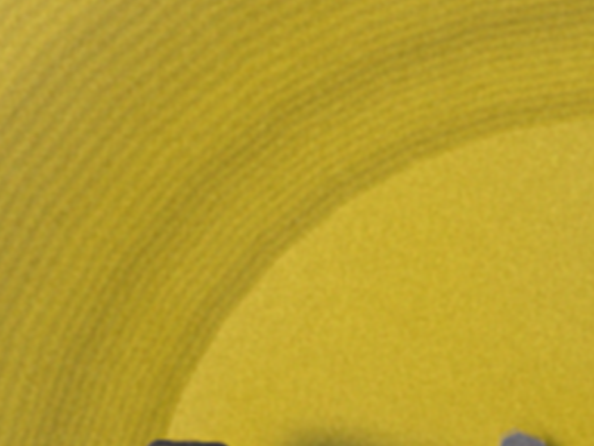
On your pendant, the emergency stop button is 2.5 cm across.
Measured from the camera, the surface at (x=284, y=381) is 12 cm away.
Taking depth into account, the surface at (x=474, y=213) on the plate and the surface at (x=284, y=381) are 4 cm apart.
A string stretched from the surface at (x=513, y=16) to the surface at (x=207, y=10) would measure 4 cm.
